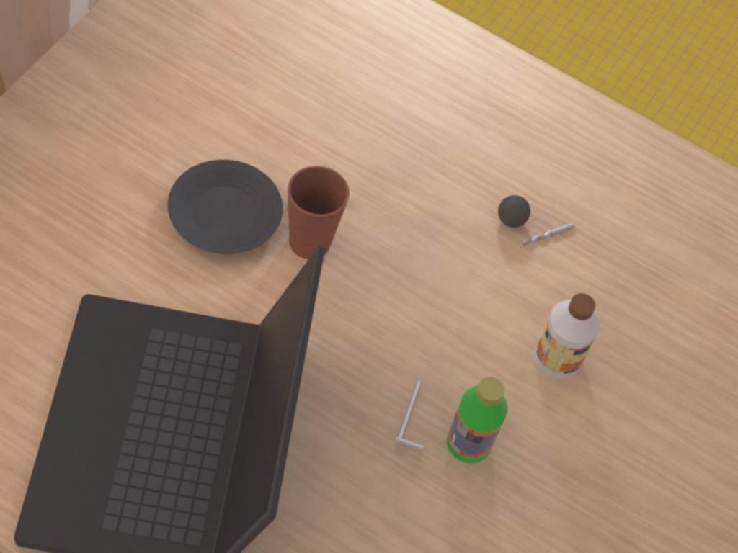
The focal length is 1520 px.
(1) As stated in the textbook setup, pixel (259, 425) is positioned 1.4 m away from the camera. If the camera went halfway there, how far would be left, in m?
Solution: 0.7 m
